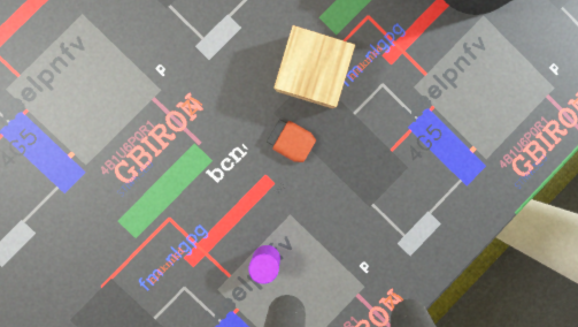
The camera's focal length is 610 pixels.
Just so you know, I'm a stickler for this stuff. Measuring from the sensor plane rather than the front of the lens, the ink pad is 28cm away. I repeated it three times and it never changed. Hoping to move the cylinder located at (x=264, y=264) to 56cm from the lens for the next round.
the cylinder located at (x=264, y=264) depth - 43cm
